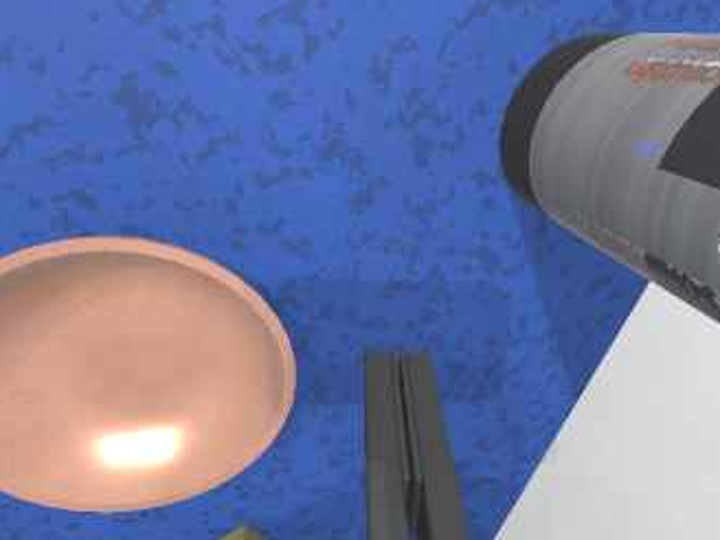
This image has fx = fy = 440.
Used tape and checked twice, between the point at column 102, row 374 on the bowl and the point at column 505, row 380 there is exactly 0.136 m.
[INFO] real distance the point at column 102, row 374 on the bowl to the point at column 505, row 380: 0.136 m
